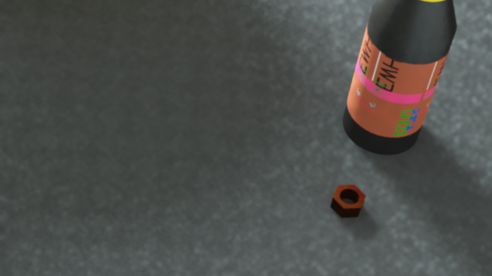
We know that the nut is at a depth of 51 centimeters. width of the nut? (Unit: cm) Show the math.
Depth = 51.0 cm (from the question)
Edge pixels: (333, 196), (362, 206)
Span in pixels = √((362 − 333)² + (206 − 196)²) = 31 px
Focal length ≈ 970 px
Real span = depth × span in pixels / focal length = 51.0 × 31 / 970 = 1.6 cm
